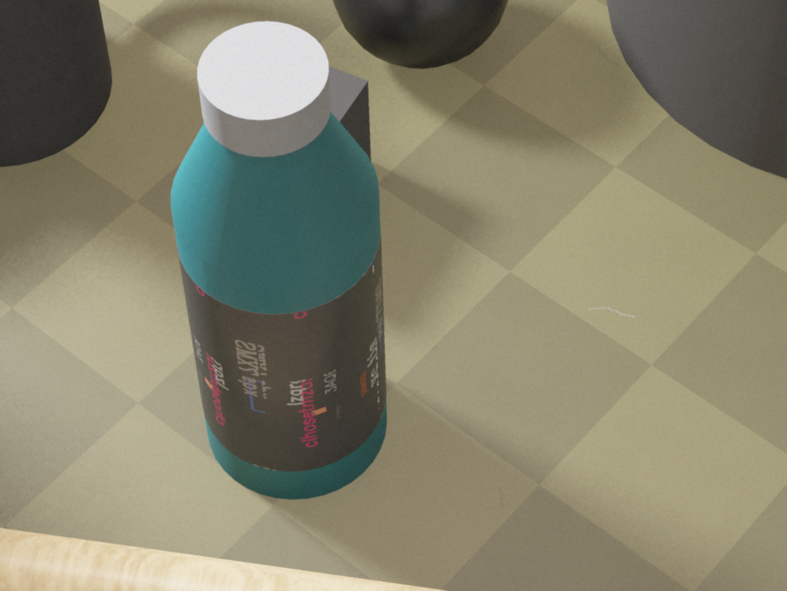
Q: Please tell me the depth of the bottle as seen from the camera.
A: 20.1 inches.
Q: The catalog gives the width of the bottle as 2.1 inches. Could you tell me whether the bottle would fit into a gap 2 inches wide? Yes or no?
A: No.
